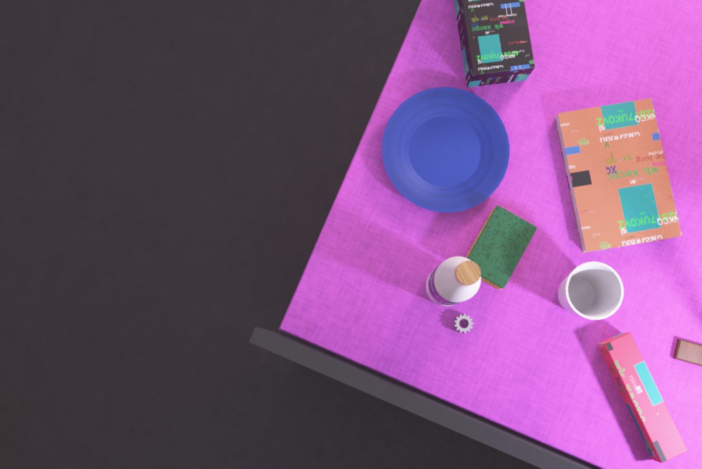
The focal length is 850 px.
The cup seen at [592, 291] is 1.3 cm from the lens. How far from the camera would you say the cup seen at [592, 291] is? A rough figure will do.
I think there's been a mix-up: it looks like 1.3 m, not 1.3 cm.

